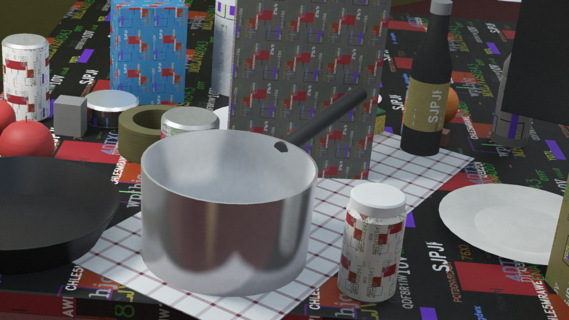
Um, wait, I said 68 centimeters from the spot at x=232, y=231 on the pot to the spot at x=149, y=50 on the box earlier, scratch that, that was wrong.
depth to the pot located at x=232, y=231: 101 centimeters
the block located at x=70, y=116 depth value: 139 centimeters
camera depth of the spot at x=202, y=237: 101 centimeters
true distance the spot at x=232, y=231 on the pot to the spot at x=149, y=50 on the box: 58 centimeters
